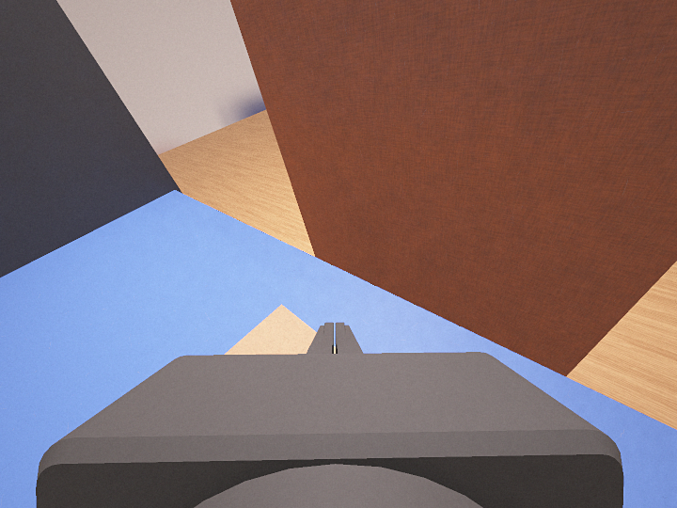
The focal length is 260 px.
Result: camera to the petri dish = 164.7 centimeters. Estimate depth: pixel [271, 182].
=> 229.9 centimeters
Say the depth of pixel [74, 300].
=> 39.4 centimeters
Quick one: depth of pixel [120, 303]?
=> 36.9 centimeters
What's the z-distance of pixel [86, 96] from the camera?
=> 49.5 centimeters
